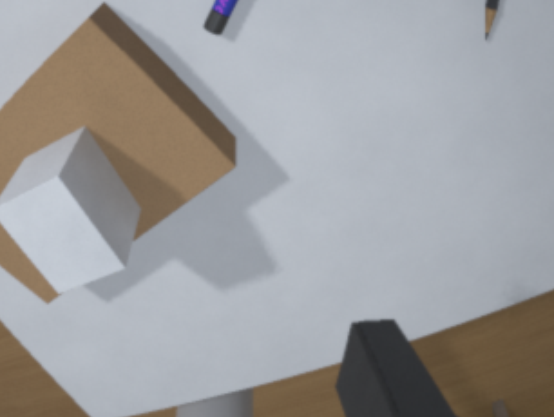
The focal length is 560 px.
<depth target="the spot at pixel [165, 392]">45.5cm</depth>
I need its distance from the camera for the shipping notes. 45.5cm
